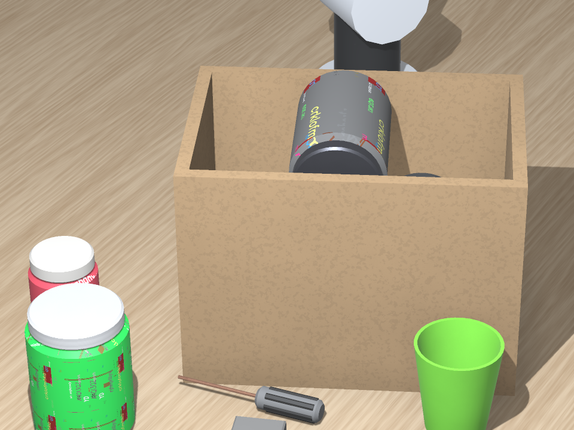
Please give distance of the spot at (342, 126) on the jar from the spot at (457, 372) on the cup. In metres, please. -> 0.24 meters
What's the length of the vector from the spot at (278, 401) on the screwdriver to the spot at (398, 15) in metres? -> 0.55 meters
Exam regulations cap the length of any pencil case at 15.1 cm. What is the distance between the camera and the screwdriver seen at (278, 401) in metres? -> 1.75 meters
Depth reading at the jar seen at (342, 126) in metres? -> 1.72 meters
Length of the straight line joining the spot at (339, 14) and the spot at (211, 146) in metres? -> 0.33 meters
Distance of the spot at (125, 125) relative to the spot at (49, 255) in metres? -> 0.46 meters
